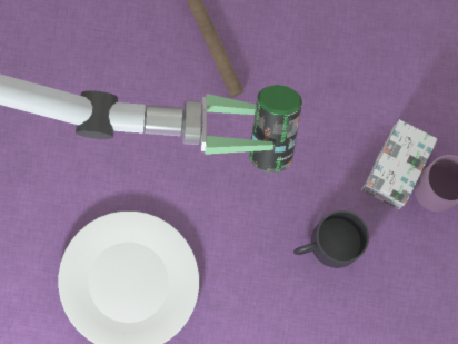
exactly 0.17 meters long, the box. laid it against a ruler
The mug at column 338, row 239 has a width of 0.13 meters.
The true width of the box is 0.09 meters.
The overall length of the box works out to 0.17 meters.
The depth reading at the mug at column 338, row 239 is 3.54 meters.
